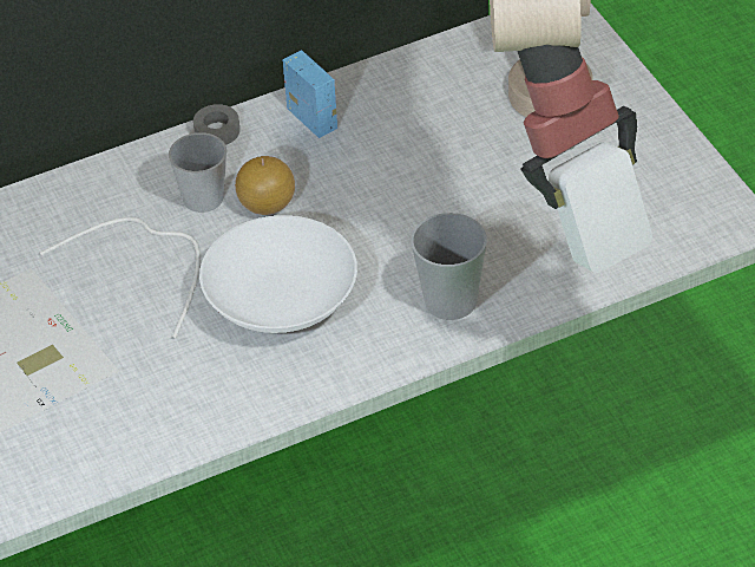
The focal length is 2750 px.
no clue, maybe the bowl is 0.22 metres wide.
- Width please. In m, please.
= 0.18
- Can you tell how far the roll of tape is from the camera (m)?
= 3.5
